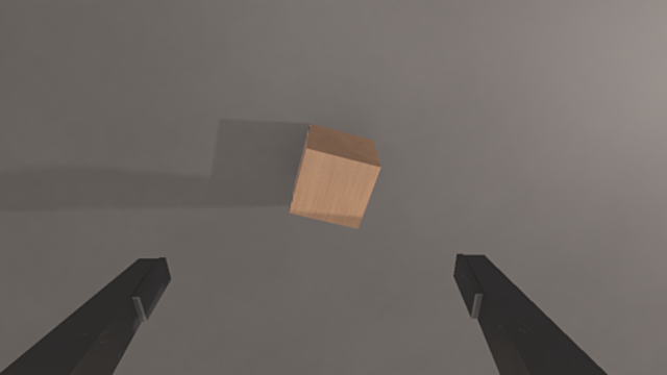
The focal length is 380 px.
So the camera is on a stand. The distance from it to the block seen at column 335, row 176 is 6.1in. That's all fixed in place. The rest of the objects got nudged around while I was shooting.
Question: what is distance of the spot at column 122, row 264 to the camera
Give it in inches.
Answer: 8.4in

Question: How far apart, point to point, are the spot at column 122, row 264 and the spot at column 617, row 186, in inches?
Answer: 10.5in

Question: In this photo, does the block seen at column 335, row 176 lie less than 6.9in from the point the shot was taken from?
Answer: yes

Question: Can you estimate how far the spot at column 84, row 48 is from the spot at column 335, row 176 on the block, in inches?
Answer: 4.7in

